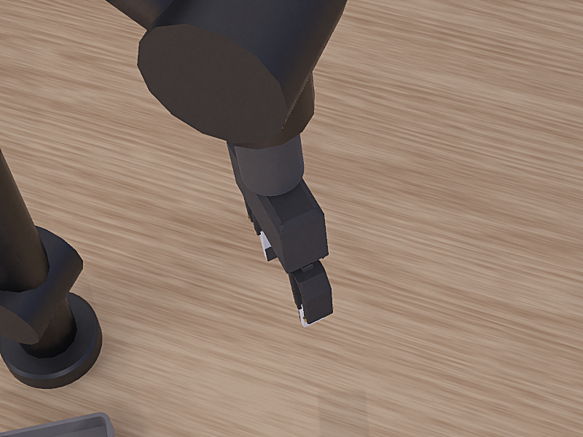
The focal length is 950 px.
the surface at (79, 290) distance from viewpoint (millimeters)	1205
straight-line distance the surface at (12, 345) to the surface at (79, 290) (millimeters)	117
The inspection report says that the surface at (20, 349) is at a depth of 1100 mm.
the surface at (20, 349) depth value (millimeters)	1100
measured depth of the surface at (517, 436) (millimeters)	1073
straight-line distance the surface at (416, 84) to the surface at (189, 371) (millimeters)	535
